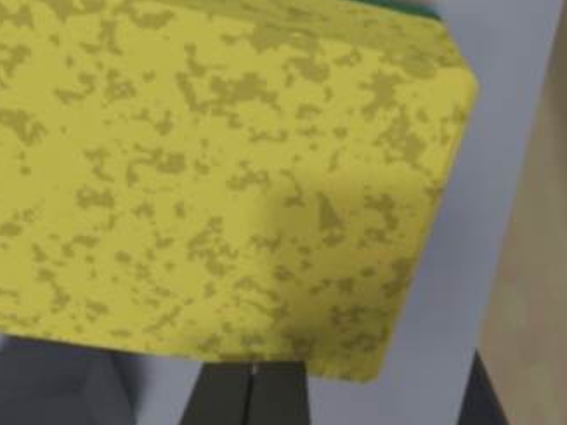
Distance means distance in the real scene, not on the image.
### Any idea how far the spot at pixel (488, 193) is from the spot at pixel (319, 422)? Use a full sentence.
A string stretched from the spot at pixel (488, 193) to the spot at pixel (319, 422) would measure 8.9cm.

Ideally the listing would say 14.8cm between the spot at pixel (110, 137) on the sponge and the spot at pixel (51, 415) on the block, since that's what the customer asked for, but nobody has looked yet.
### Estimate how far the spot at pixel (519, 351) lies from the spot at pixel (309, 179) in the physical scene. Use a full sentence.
The segment joining the spot at pixel (309, 179) and the spot at pixel (519, 351) has a length of 132.5cm.

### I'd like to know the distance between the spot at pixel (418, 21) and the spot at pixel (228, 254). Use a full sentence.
The segment joining the spot at pixel (418, 21) and the spot at pixel (228, 254) has a length of 5.5cm.

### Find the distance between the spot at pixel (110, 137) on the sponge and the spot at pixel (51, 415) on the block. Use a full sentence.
The Euclidean distance from the spot at pixel (110, 137) on the sponge to the spot at pixel (51, 415) on the block measures 9.4cm.

